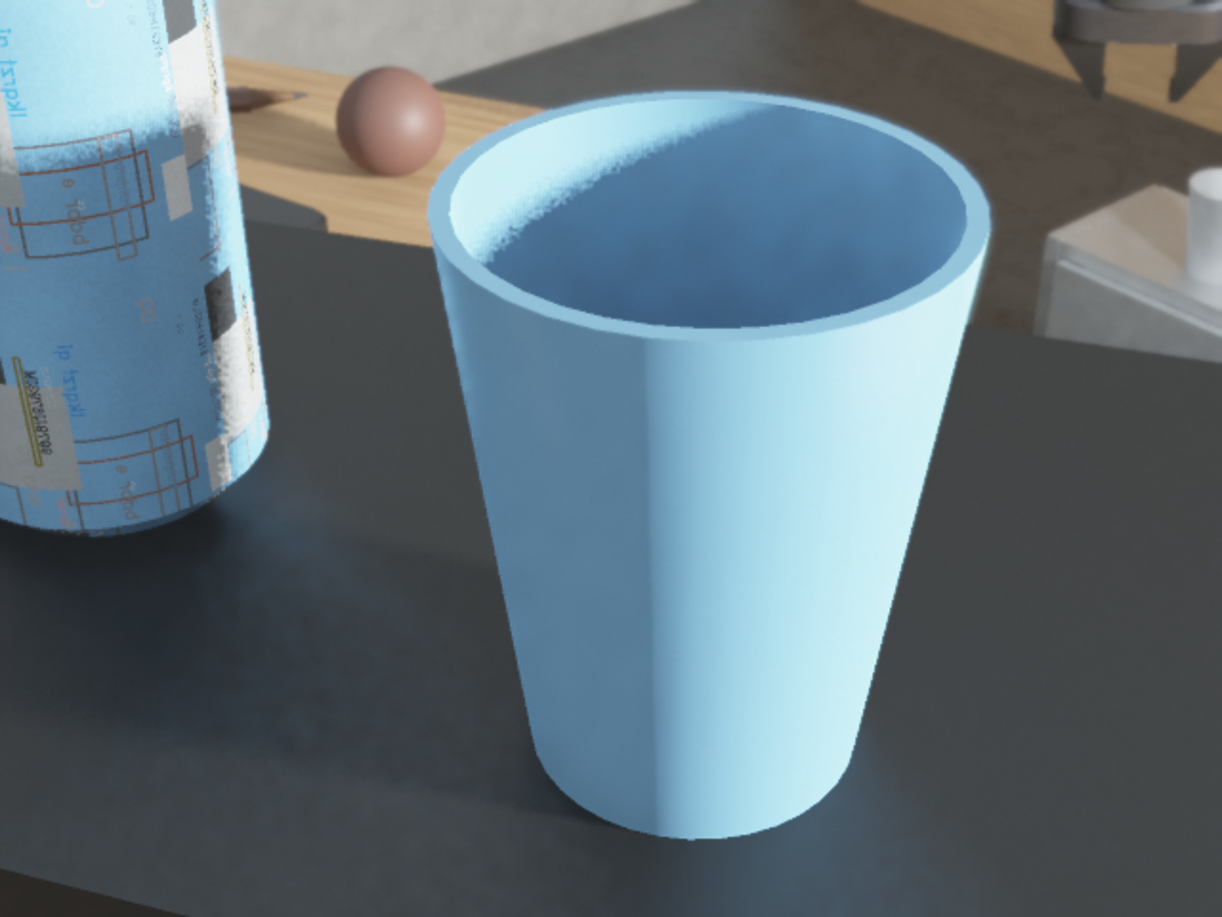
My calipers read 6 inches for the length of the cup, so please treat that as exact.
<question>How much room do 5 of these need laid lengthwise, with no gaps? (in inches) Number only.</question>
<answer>30</answer>
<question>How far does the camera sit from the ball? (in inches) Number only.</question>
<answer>35</answer>
